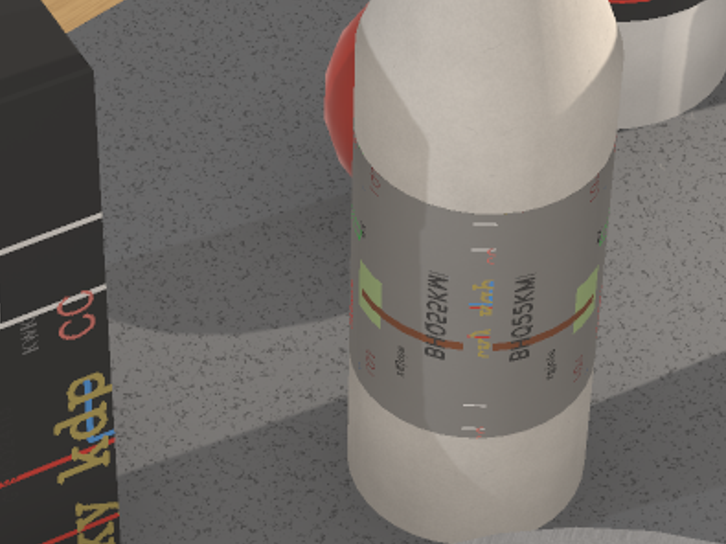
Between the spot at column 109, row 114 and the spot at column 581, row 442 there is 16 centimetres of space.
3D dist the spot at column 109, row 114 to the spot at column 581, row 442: 16 centimetres.
